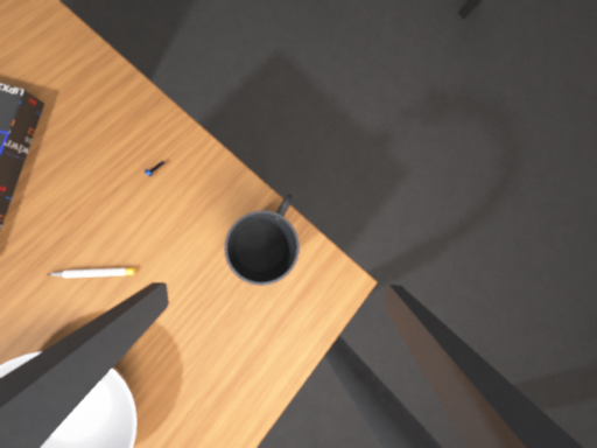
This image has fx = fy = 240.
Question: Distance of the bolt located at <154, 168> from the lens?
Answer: Depth: 33.7 cm.

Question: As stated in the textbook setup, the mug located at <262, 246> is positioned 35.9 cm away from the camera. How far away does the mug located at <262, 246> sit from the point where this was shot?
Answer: Depth: 35.9 cm.

